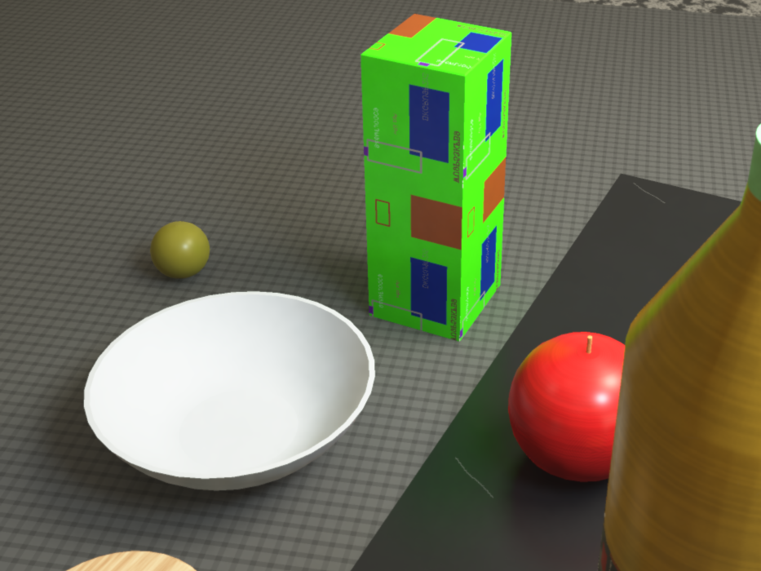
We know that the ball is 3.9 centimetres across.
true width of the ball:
3.9 centimetres.
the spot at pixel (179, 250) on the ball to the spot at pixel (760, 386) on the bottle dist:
52.8 centimetres.
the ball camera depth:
75.6 centimetres.
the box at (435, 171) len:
20.4 centimetres.
